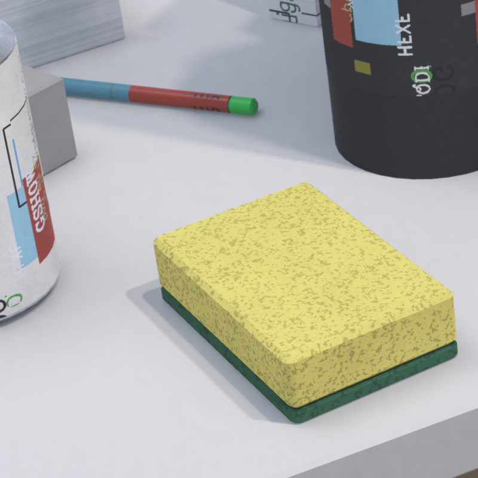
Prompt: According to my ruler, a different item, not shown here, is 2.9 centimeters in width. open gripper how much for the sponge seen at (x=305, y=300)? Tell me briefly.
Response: Width-wise, the sponge seen at (x=305, y=300) comes in at 7.6 centimeters.

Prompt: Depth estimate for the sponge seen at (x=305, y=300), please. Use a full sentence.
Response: Along the camera's viewing axis, the sponge seen at (x=305, y=300) is 73.5 centimeters out.

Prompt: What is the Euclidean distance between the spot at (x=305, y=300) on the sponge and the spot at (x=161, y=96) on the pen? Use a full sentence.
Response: The distance from the spot at (x=305, y=300) on the sponge to the spot at (x=161, y=96) on the pen is 23.6 centimeters.

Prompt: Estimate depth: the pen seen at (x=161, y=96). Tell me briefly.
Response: The depth of the pen seen at (x=161, y=96) is 94 centimeters.

